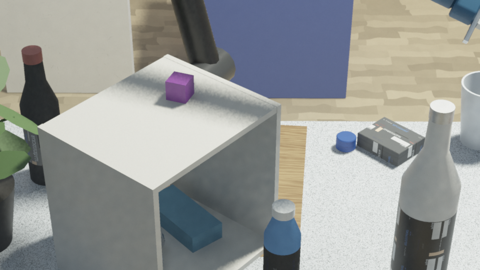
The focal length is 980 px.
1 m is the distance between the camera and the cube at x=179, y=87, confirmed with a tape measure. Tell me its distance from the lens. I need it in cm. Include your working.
Depth ~ 100.0 cm, as given
No estimate is needed, so the answer is 100.0 cm.
